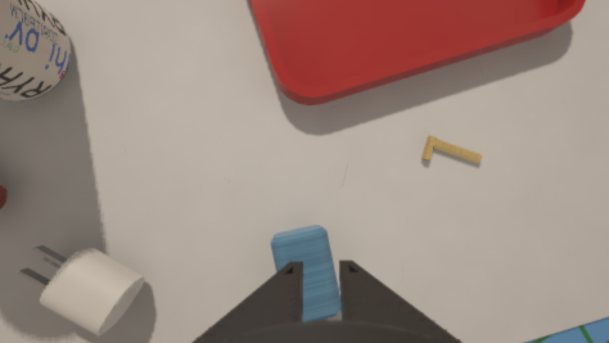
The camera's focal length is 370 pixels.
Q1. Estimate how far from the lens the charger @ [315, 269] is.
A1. about 186 mm

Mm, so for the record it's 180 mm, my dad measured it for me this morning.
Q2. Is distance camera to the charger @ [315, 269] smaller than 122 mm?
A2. no

